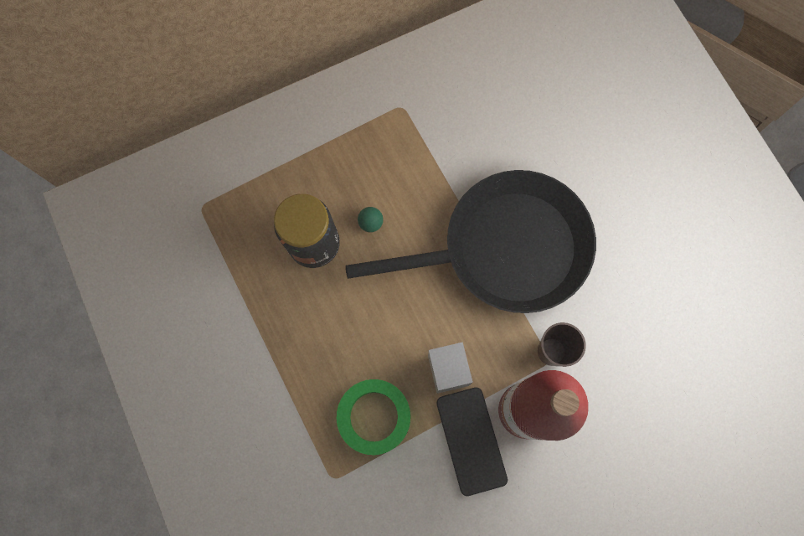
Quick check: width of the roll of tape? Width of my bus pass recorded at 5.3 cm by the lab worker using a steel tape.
11.4 cm.

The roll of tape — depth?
109 cm.

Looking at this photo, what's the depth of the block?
104.3 cm.

